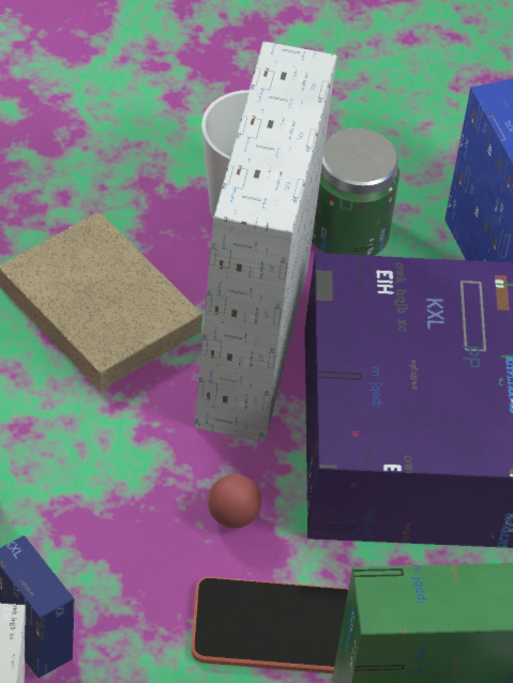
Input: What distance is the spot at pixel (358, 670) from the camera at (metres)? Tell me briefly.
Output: Roughly 1.82 m from the viewpoint.
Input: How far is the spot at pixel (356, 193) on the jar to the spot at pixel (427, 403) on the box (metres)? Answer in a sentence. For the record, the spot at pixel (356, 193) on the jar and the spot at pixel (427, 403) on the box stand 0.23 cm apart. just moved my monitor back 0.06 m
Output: Roughly 0.23 m. The 0.23 cm figure must have the wrong number or unit.
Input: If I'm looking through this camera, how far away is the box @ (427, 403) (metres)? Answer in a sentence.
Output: It's roughly 2.04 m from the lens.
